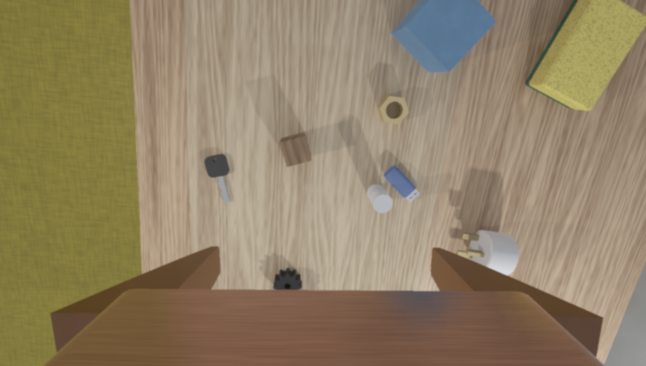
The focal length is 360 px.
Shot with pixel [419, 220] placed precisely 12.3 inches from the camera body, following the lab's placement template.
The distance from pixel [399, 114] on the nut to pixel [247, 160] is 5 inches.
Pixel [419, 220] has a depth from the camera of 12.3 inches.
